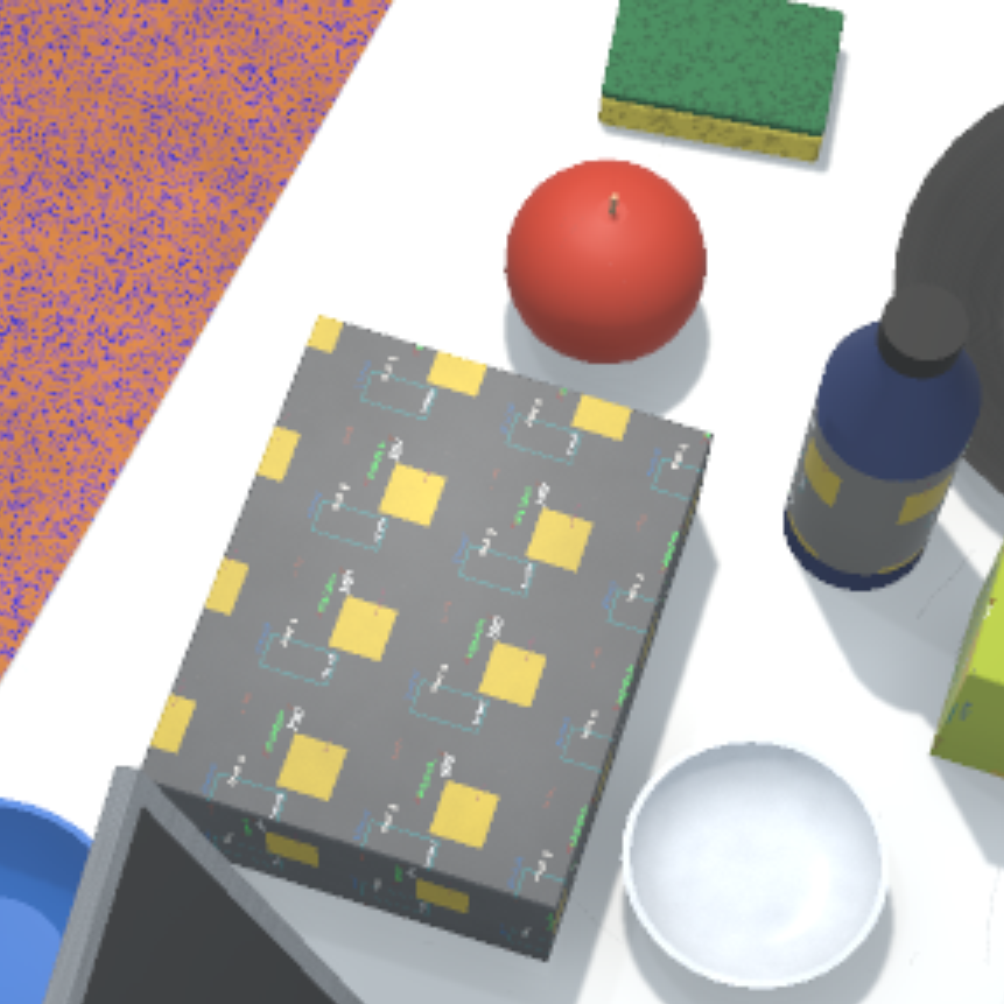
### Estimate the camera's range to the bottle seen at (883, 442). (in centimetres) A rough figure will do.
102 cm

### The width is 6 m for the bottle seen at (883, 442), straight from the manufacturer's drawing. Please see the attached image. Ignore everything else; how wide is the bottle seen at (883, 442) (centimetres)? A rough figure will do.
Roughly 6 cm. The 6 m figure must have the wrong number or unit.

